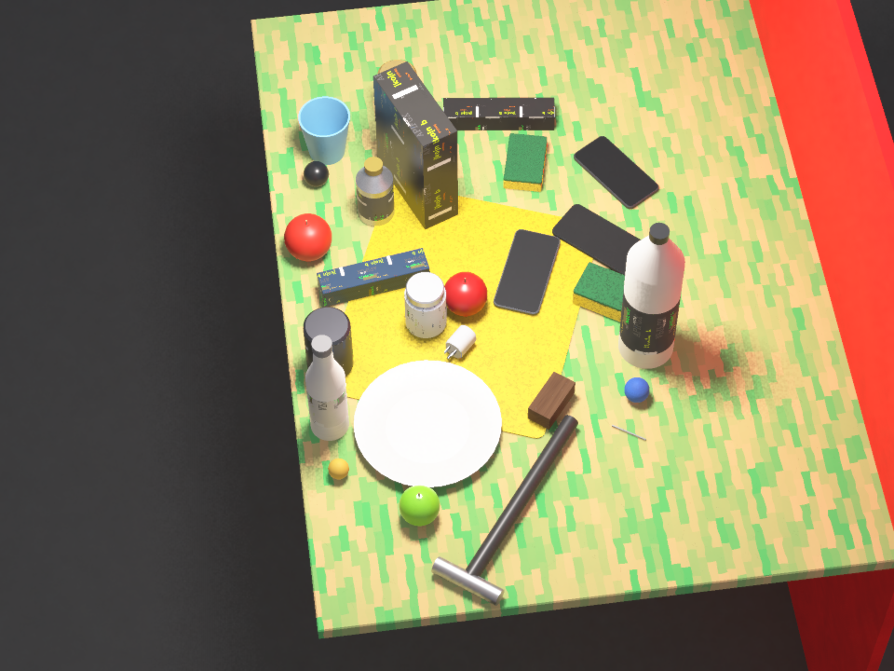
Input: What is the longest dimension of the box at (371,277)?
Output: 0.18 m
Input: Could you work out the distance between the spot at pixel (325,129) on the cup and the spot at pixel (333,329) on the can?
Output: 0.48 m
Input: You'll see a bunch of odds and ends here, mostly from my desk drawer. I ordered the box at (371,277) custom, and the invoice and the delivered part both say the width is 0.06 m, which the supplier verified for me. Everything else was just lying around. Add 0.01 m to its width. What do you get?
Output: 0.07 m
